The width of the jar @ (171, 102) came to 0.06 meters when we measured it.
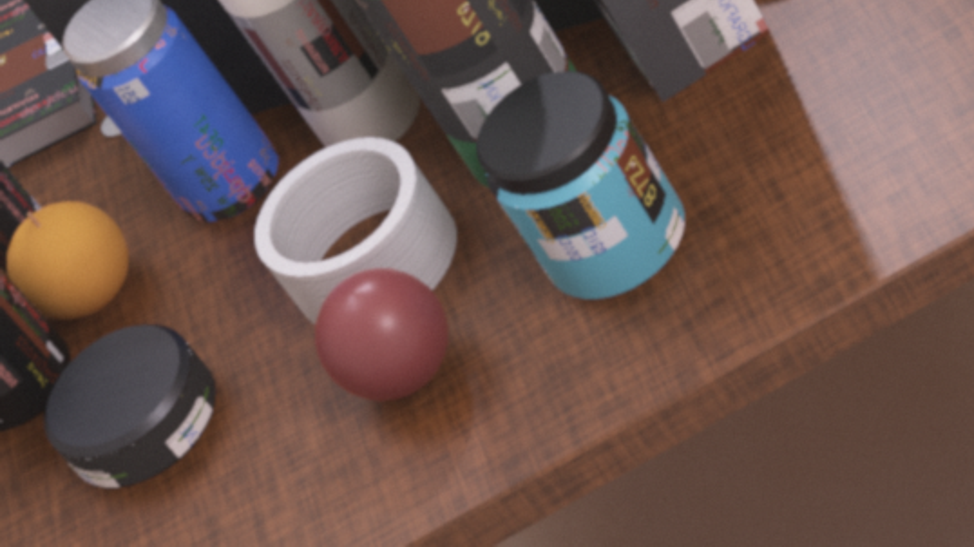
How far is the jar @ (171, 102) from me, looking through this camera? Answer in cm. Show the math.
Physical size = 6.0 cm (given)
Opposite edges: (125, 137), (216, 69)
Apparent size = sqrt((216 - 125)^2 + (137 - 69)^2) = 114 px
Focal length: about 2860 px
Depth = focal length * physical size / apparent size = 2860 * 6.0 / 114 = 150.5 cm
